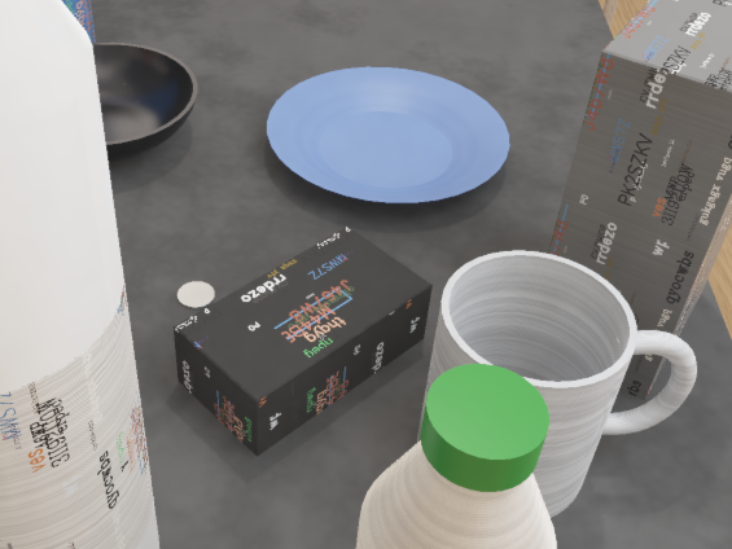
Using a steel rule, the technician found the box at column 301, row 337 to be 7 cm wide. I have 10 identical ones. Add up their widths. 70 cm
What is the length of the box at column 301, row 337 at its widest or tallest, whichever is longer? 12.1 cm
